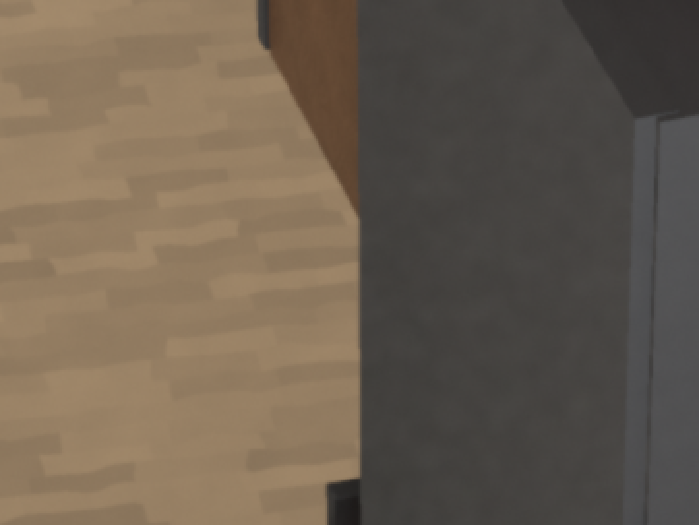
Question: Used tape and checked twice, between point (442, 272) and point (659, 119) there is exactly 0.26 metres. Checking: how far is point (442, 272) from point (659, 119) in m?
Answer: 0.26 metres

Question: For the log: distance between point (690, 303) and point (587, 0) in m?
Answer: about 0.1 metres

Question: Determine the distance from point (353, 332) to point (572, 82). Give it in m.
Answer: about 1.83 metres

